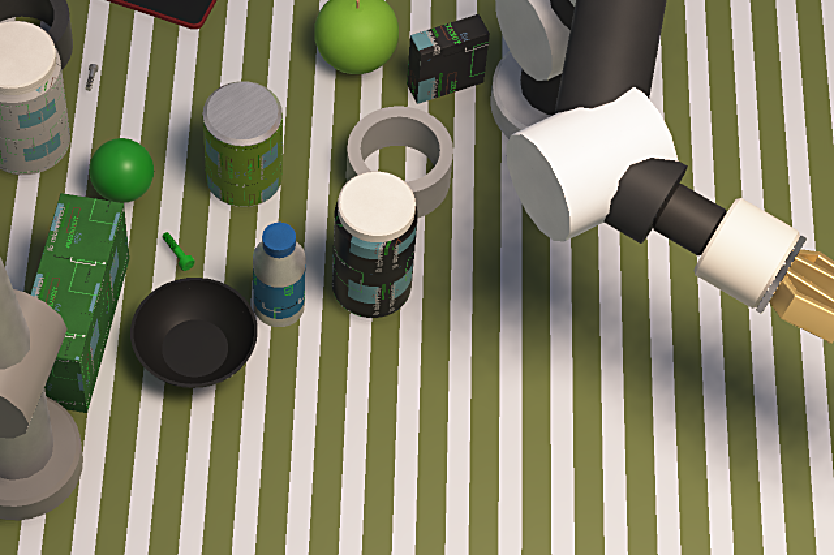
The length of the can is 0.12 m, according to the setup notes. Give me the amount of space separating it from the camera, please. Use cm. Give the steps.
True size = 12.0 cm (as stated)
Endpoints: (243, 81), (243, 206)
Size in pixels = 206 − 81 = 125 px
Focal length ≈ 2310 px
Distance = focal length × true size / size in pixels = 2310 × 12.0 / 125 = 221.8 cm
